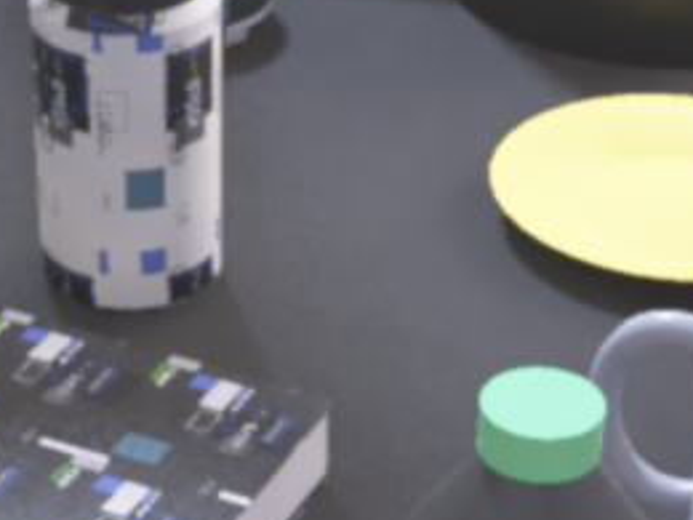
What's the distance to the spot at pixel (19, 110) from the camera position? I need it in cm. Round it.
104 centimetres

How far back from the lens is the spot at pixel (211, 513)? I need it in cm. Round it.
76 centimetres

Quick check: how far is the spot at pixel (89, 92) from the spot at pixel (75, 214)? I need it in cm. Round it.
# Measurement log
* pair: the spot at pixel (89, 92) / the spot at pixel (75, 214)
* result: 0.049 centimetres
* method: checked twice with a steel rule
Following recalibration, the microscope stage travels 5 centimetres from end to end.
About 5 centimetres, going by the photo. Is 0.049 centimetres a typo?

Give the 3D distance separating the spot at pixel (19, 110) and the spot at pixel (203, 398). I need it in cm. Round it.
26 centimetres

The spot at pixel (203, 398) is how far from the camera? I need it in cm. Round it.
81 centimetres

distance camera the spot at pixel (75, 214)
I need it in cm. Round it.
88 centimetres

